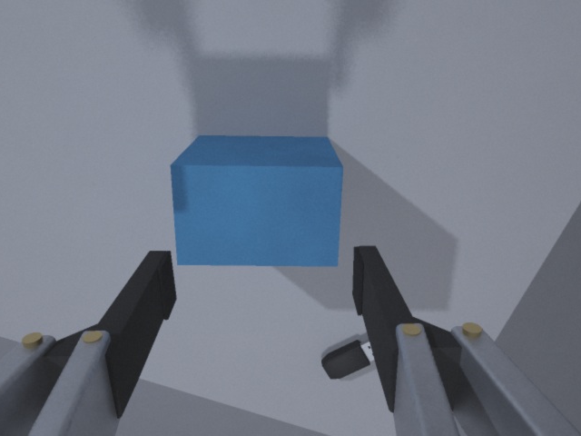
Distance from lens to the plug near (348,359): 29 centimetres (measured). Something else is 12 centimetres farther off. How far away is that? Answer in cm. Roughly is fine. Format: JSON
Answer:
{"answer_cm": 41}
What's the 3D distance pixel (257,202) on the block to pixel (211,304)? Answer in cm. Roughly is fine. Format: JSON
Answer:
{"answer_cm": 12}
